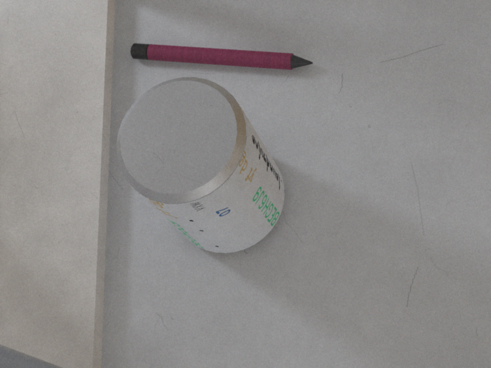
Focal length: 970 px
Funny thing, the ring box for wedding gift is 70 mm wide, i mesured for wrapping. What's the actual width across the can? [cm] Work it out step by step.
Depth: about 53.2 cm
Endpoints: (158, 211), (248, 120)
Apparent span = sqrt((248 - 158)^2 + (211 - 120)^2) = 128 px
Physical span = depth * apparent span / focal length = 53.2 * 128 / 970 = 7.0 cm
